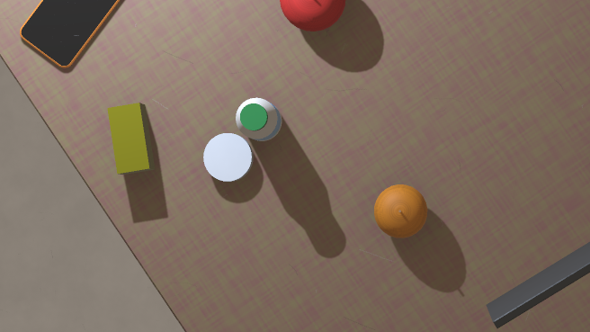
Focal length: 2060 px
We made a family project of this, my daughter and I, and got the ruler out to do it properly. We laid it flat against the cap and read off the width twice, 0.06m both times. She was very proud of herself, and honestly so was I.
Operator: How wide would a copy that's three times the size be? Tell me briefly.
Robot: That would be 0.18m.
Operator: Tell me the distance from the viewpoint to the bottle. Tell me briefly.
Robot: The depth is 2.41m.
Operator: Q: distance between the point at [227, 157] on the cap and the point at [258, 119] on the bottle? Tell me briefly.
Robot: It comes to 0.11m.
